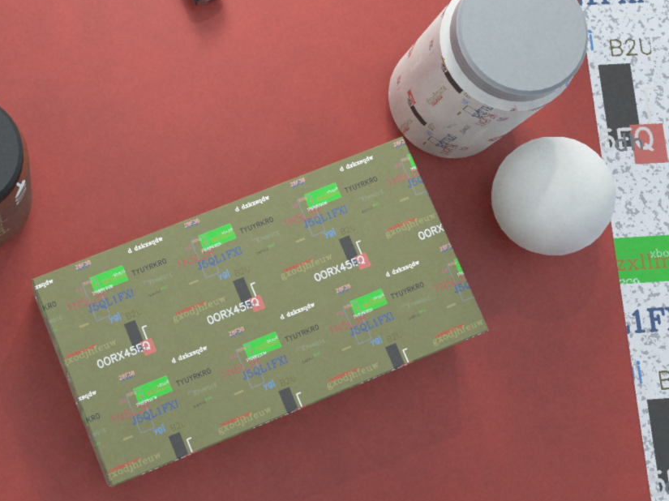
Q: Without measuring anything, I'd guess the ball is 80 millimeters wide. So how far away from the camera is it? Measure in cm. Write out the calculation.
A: Physical size ~ 6.5 cm
Edges: (491, 196), (615, 196)
Size in pixels = 615 - 491 = 124 px
Focal length ~ 1280 px
Distance = focal length * physical size / size in pixels = 1280 * 6.5 / 124 = 67.1 cm
